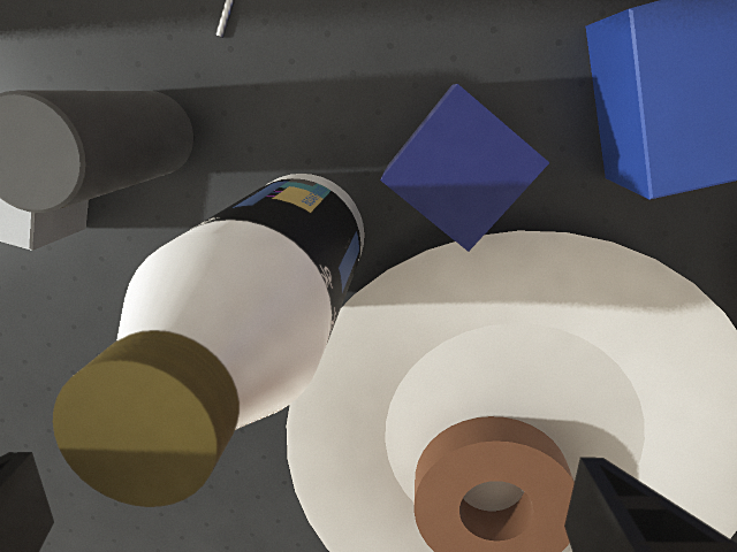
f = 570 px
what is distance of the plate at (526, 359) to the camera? About 24.6 cm.
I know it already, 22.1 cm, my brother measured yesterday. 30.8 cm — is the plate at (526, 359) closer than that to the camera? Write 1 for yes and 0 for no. 1
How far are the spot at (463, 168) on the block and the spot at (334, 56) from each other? About 6.5 cm.
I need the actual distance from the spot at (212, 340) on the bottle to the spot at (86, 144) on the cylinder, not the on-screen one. About 7.5 cm.
